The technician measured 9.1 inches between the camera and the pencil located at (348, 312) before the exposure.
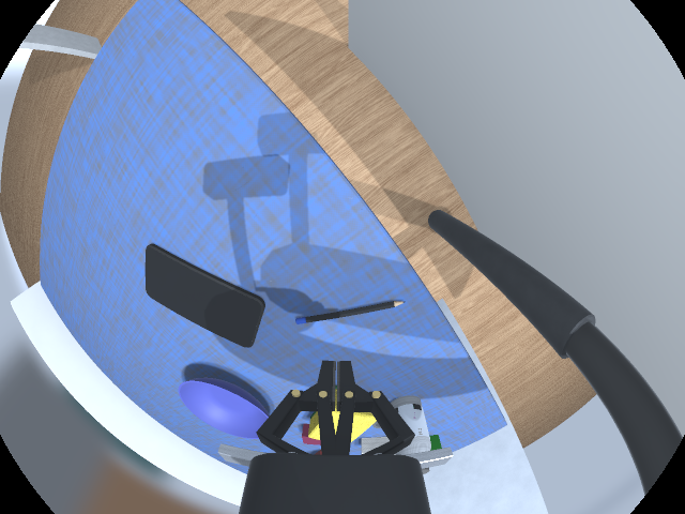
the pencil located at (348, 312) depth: 9.1 inches
